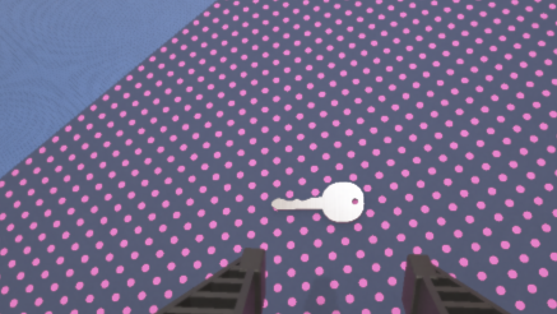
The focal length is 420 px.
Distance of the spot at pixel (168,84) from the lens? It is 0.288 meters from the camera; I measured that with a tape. 0.288 meters
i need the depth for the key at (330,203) 0.228 meters
